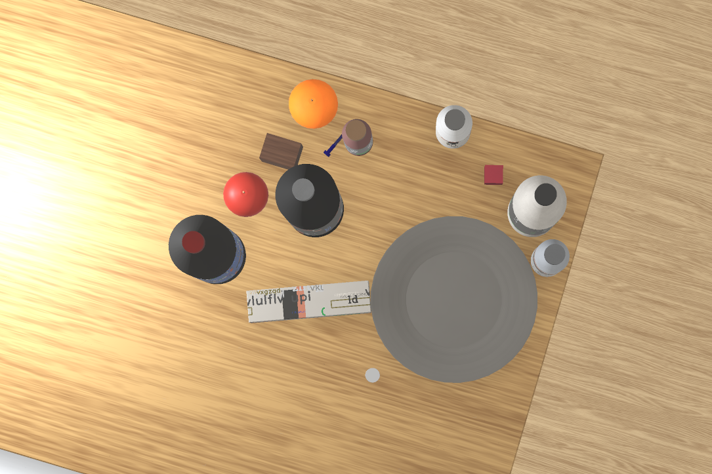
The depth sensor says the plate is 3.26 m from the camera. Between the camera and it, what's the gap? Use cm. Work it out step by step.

Depth = 326.0 cm (given)
So the depth is 326.0 cm.
